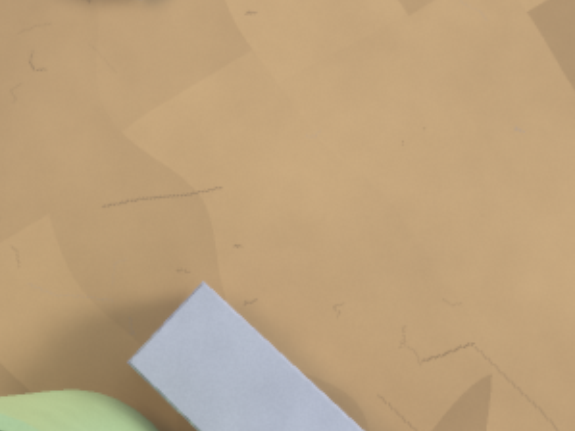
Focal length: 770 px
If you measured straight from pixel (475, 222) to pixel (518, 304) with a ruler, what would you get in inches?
1.2 inches
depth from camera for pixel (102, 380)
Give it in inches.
9.6 inches
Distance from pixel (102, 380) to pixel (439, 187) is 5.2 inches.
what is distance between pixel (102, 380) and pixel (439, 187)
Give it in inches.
5.2 inches
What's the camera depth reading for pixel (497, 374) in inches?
10.2 inches
